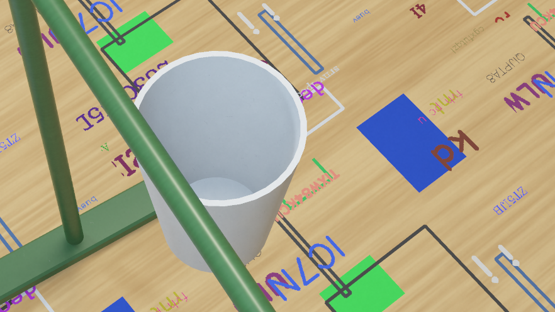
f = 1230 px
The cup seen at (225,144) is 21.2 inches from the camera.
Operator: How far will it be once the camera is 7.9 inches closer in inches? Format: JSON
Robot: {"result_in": 13.3}
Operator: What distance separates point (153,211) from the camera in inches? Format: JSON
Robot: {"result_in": 30.4}
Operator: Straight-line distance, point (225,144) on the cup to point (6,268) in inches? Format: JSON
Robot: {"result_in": 10.4}
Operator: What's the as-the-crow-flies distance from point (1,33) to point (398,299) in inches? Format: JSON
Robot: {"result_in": 12.8}
